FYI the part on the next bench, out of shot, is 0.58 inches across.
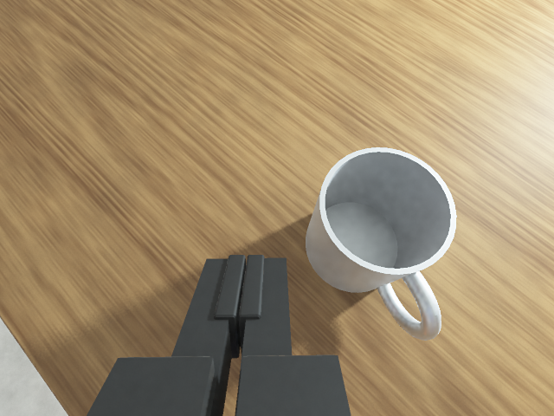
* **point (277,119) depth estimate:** 11.5 inches
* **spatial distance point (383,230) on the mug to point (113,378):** 8.5 inches
